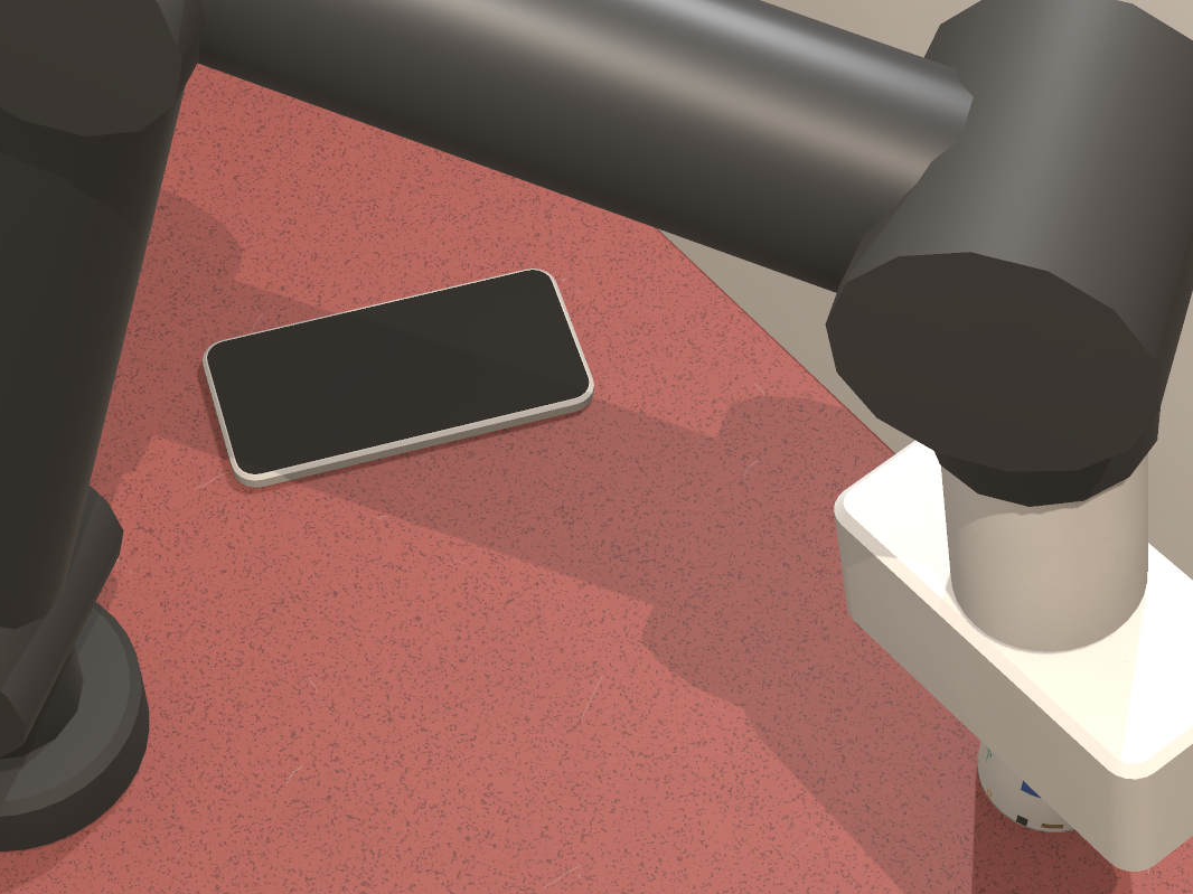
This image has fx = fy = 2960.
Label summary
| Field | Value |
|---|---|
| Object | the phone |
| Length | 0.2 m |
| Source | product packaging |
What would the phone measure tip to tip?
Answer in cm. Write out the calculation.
True size: about 20.0 cm (from the question)
There's nothing to calculate: the length is 20.0 cm.
